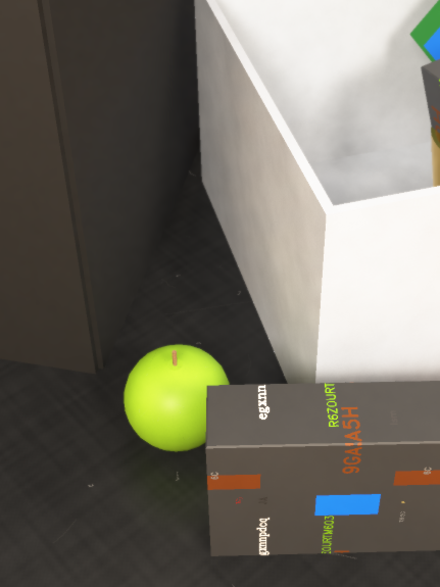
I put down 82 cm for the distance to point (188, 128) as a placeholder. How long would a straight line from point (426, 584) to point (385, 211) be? ~19.4 cm
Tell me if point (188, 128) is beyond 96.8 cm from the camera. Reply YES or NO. NO
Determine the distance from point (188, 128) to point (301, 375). 25.7 cm or so.
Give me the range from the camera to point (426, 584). The depth is 49.9 cm.
